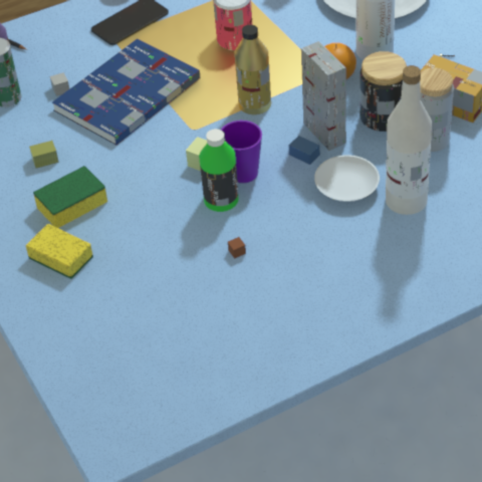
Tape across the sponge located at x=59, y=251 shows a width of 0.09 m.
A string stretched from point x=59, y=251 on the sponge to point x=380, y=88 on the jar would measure 0.85 m.
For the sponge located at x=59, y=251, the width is 0.09 m.
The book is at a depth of 3.5 m.
